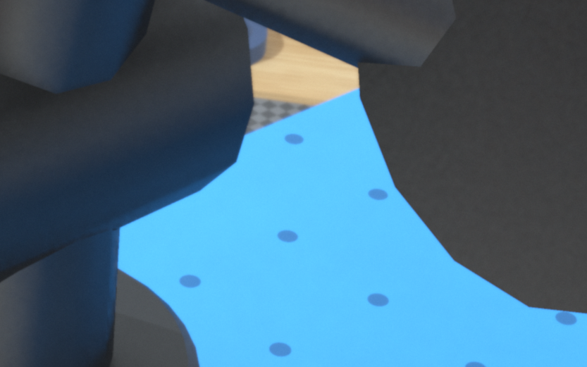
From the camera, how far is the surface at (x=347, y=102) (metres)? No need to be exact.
Roughly 0.79 m.
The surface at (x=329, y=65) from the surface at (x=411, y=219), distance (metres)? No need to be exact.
Roughly 1.58 m.
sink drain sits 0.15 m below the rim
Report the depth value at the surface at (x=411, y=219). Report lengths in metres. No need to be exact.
Roughly 0.73 m.
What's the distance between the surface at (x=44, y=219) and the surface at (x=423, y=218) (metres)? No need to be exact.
Roughly 0.11 m.
